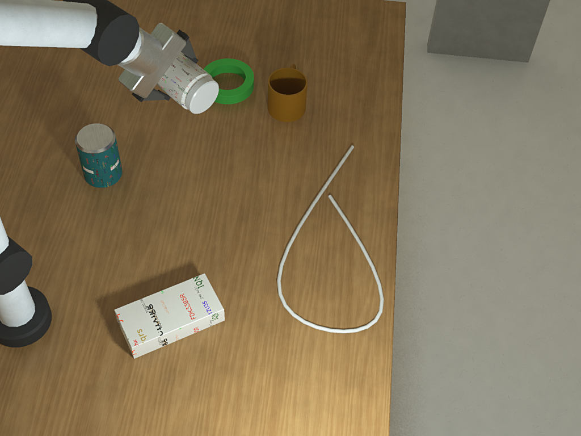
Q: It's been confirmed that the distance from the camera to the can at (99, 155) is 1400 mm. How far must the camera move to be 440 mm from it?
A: 960 mm
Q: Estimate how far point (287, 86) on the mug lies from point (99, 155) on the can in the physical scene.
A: 394 mm
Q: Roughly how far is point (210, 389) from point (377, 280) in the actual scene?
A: 321 mm
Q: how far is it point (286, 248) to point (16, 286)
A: 436 mm
